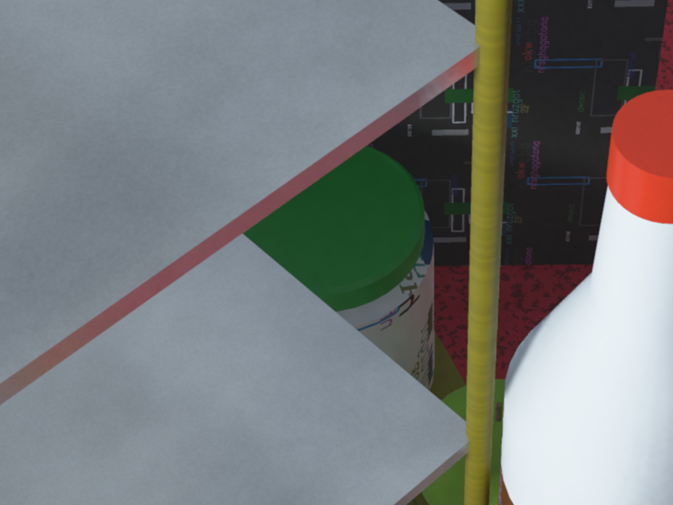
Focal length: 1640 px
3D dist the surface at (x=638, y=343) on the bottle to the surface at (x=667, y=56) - 43.2 cm
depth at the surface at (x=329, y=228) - 63.6 cm
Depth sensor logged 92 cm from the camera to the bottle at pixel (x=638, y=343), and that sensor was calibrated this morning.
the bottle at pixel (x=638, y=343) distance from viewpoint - 92 cm
